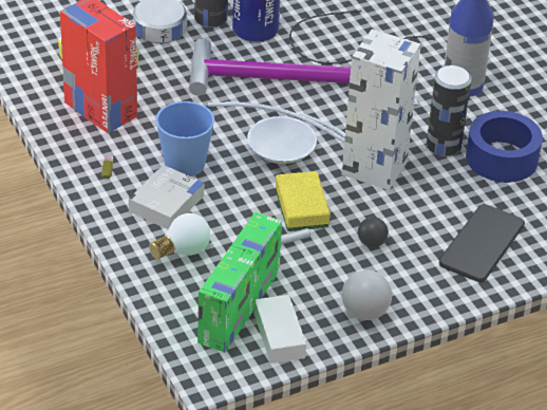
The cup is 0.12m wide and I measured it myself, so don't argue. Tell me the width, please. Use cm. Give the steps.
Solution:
Actual size = 12.0 cm (given)
Answer: 12.0 cm
